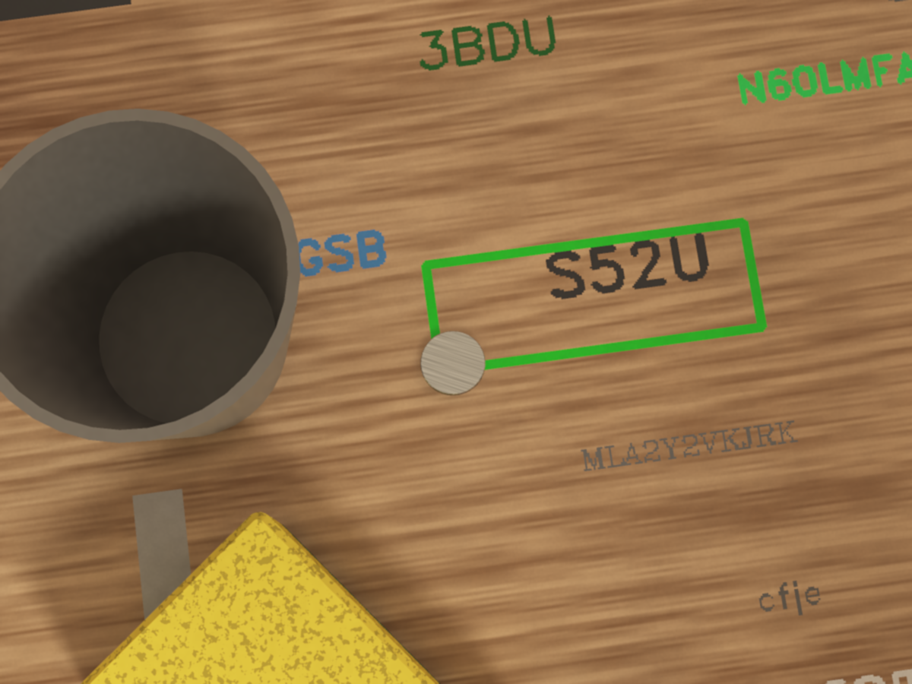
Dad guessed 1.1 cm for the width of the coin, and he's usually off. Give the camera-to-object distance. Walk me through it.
True size ≈ 1.8 cm
Edges: (421, 358), (484, 367)
Apparent size = √((484 - 421)² + (367 - 358)²) = 64 px
Focal length ≈ 1550 px
Depth = focal length · true size / apparent size = 1550 · 1.8 / 64 = 43.6 cm
